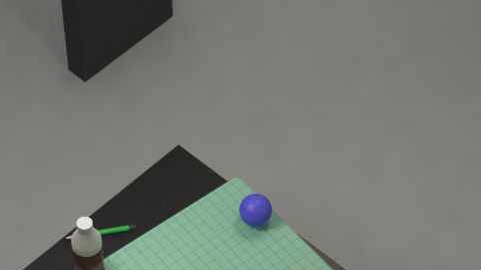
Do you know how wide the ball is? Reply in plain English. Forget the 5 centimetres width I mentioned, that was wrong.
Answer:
About 6 centimetres.
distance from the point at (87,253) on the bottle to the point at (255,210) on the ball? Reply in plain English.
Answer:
Roughly 36 centimetres in a straight line.
